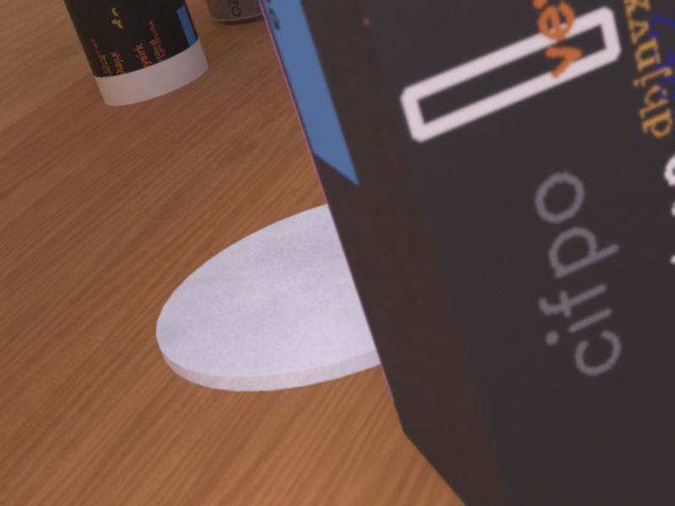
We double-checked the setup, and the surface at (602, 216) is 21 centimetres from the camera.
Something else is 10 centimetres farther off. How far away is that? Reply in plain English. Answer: It works out to 31 centimetres.
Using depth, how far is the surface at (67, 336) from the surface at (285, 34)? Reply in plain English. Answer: It comes to 20.6 centimetres.
